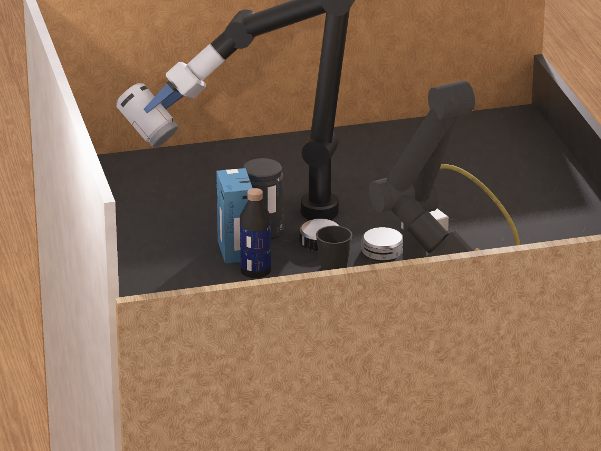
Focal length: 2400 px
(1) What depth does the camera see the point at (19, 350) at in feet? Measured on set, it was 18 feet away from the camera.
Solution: 18
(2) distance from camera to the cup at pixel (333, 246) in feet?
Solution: 13.8
